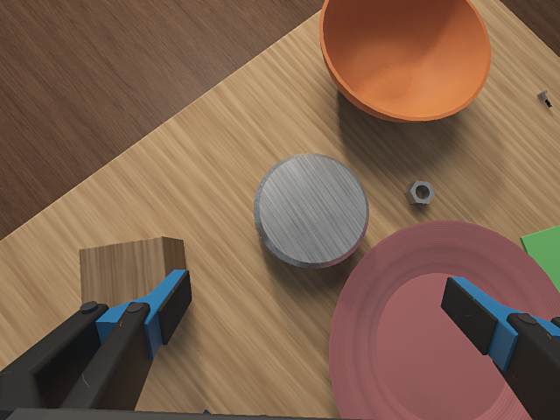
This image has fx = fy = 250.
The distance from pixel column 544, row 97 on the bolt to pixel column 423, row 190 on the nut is 16.8 cm.
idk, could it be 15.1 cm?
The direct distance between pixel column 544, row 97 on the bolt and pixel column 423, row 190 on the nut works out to 16.8 cm.
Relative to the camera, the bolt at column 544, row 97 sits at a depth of 25.1 cm.
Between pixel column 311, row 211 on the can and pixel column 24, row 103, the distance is 113.9 cm.
